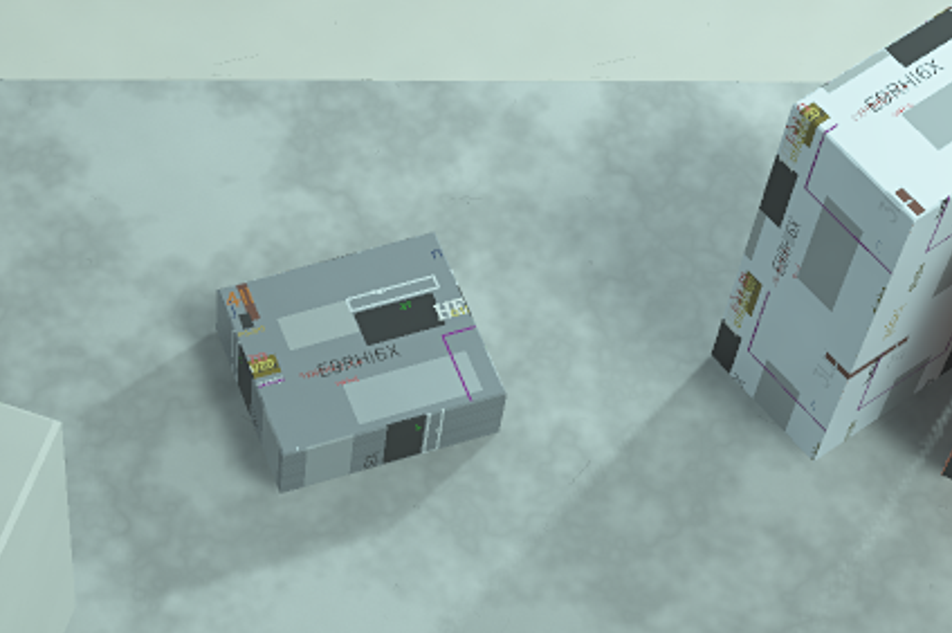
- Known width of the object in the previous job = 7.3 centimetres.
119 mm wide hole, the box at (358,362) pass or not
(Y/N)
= Y
